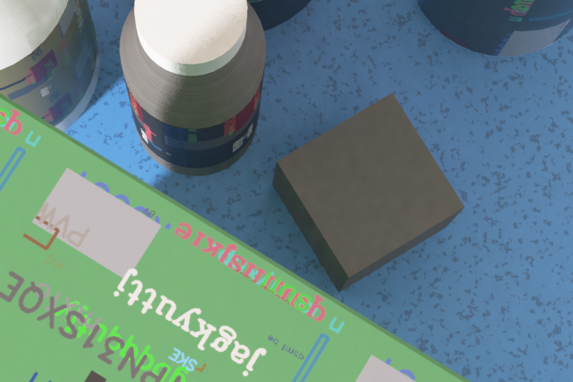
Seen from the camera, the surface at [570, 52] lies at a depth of 22.9 inches.
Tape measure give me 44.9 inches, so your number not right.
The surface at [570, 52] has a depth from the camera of 44.9 inches.
